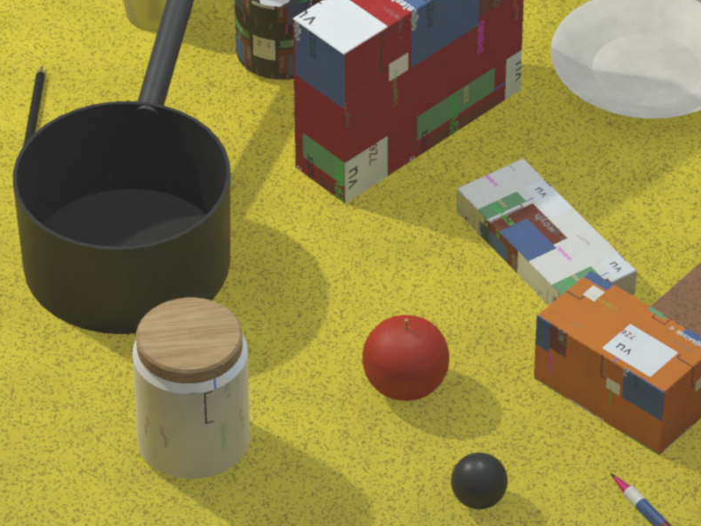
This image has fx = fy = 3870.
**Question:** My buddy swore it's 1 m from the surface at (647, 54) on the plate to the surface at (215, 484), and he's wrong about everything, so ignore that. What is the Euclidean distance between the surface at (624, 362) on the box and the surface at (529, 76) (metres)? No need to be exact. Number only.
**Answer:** 0.4

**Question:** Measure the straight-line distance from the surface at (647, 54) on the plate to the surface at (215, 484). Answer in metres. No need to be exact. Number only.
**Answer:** 0.6

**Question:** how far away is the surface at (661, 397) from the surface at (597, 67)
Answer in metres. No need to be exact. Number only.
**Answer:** 0.4

